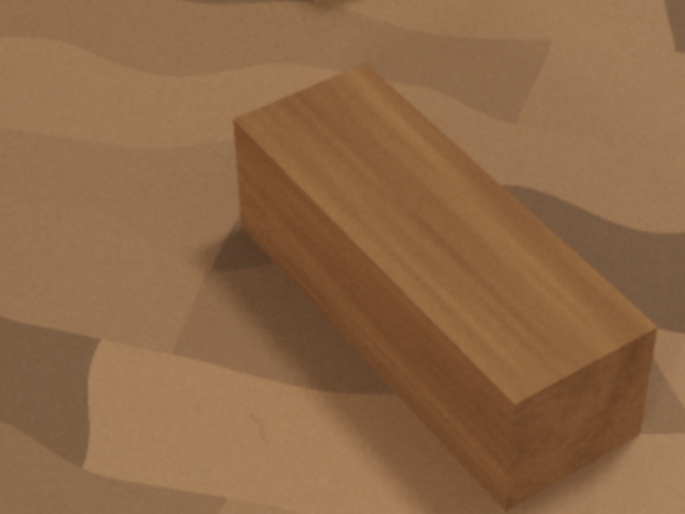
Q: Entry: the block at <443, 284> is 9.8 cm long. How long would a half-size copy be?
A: 4.9 cm
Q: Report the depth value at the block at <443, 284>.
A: 32 cm
